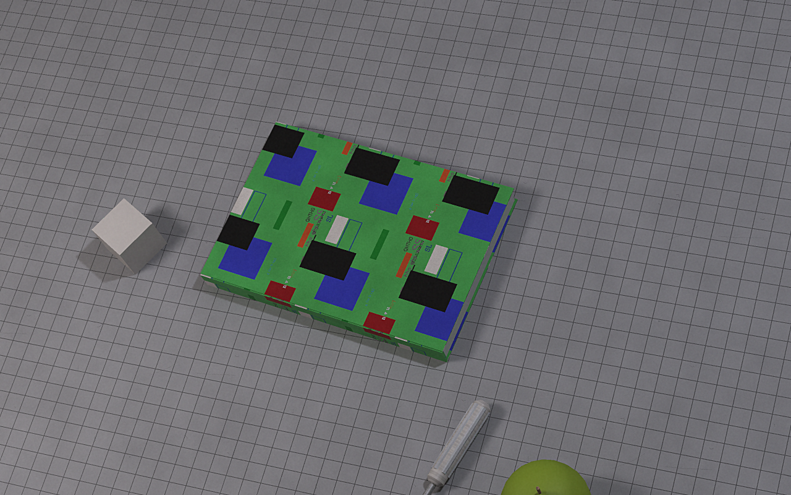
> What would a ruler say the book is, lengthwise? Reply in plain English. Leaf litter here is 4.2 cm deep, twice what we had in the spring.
The longest visible dimension of the book is 22 cm.
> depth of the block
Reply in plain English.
Measured from the camera, the block is 147 cm away.
